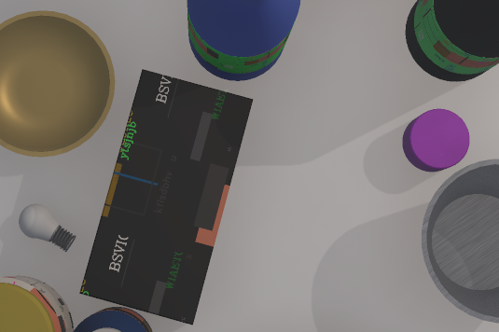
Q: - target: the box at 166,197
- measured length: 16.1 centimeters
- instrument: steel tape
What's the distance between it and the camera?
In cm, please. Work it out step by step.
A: Actual size = 16.1 cm (as stated)
Edges: (136, 309), (198, 84)
Apparent size = √((198 - 136)² + (309 - 84)²) = 233 px
Focal length ≈ 1580 px
Depth = focal length × actual size / apparent size = 1580 × 16.1 / 233 = 109.2 cm
